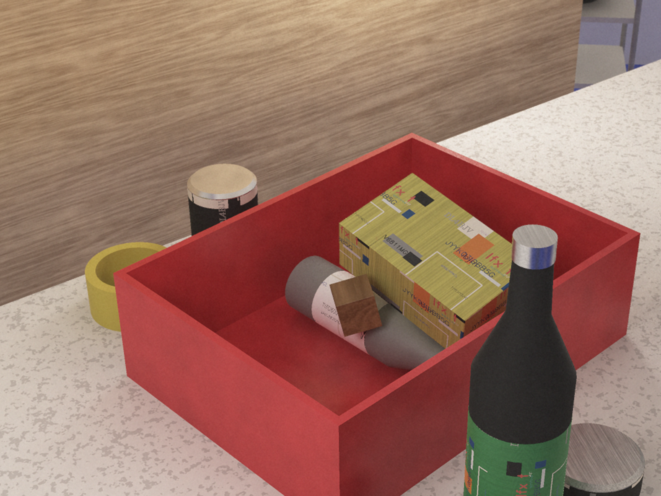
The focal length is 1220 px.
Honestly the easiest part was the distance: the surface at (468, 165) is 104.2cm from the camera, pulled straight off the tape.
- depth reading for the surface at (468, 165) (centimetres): 104.2
